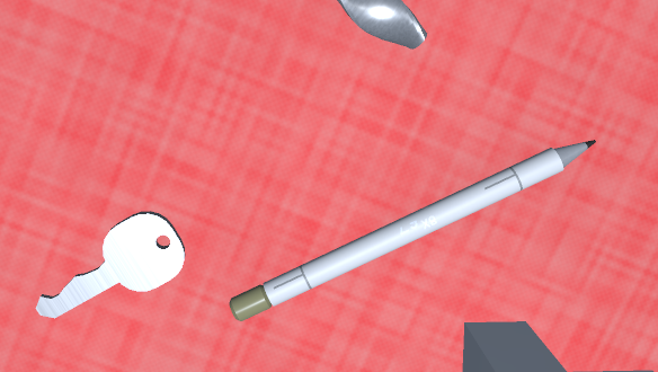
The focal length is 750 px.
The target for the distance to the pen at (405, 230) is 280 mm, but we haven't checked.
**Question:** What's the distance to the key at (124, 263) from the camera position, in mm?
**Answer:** 204 mm.

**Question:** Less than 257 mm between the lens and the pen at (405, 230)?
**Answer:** Yep.

